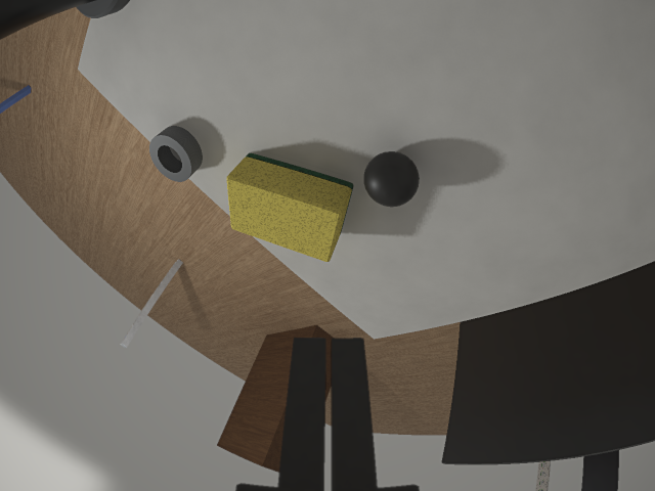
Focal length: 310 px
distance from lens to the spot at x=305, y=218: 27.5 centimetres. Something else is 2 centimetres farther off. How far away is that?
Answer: Going by the figure you gave, it's 29.5 centimetres.
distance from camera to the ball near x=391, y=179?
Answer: It's 22.4 centimetres away.
